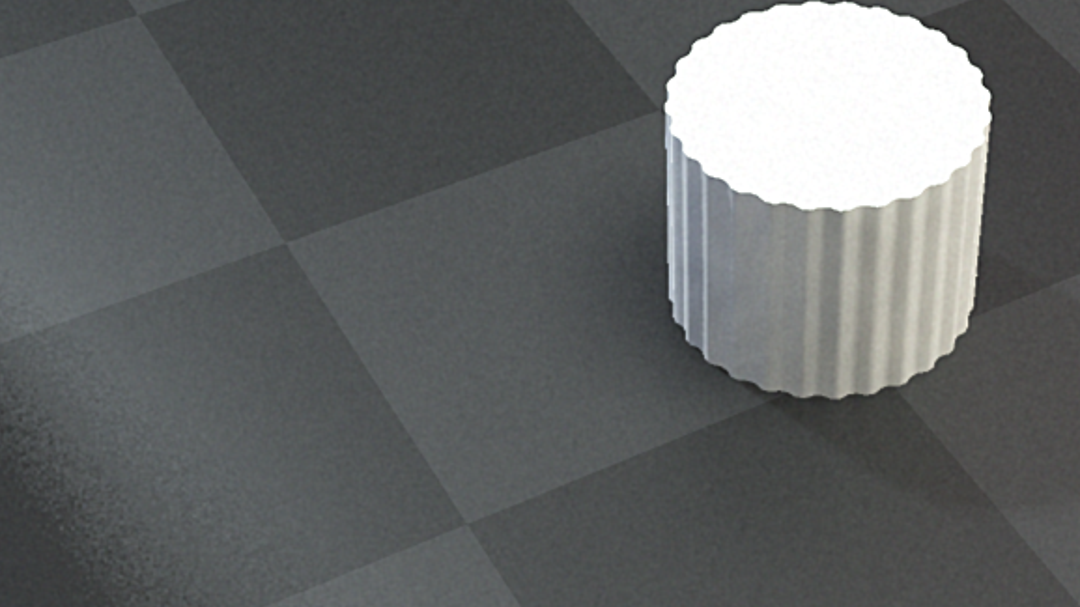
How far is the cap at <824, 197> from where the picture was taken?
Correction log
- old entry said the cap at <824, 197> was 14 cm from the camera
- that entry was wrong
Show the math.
Actual size ≈ 3.3 cm
Edge pixels: (667, 192), (982, 209)
Size in pixels = √((982 − 667)² + (209 − 192)²) = 315 px
Focal length ≈ 2640 px
Depth = focal length × actual size / size in pixels = 2640 × 3.3 / 315 = 27.7 cm
